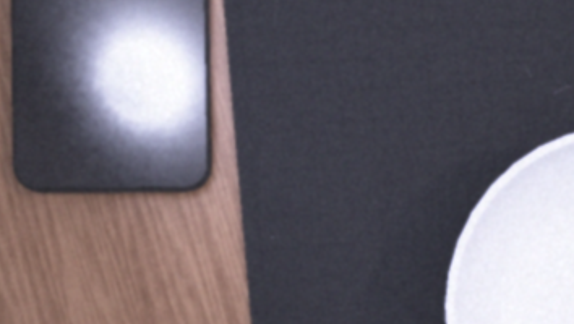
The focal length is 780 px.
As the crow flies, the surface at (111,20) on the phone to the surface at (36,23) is 0.03 meters.
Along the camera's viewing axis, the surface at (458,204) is 0.33 meters out.
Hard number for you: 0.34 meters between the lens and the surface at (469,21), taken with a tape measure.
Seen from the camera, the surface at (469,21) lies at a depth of 0.34 meters.
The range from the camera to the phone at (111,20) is 0.33 meters.
